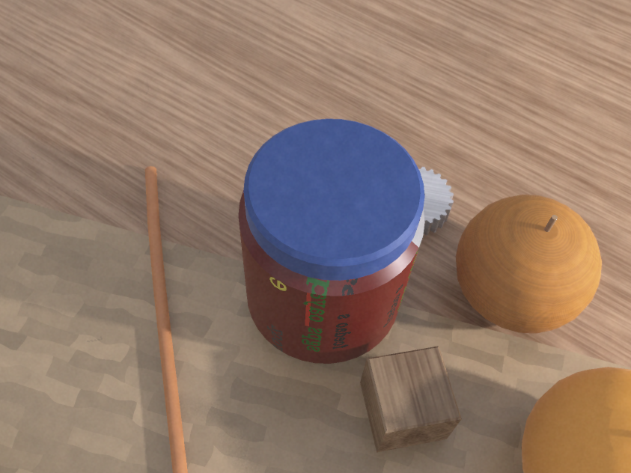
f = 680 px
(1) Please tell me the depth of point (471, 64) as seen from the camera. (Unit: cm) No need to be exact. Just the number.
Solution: 44
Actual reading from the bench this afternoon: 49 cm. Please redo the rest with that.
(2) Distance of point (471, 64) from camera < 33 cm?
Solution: no
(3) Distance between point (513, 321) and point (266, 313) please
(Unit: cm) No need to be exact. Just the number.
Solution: 13
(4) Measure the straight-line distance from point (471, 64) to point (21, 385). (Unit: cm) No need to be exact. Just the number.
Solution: 36
